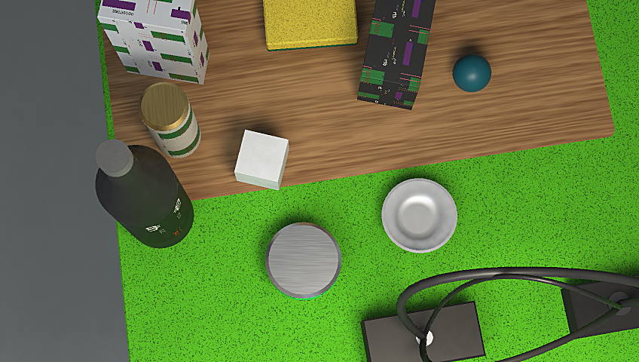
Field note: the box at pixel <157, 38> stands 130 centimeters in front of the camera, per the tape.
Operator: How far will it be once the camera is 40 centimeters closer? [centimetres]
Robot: 90 centimeters.
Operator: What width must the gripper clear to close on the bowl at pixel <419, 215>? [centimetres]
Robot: About 10.1 centimeters.
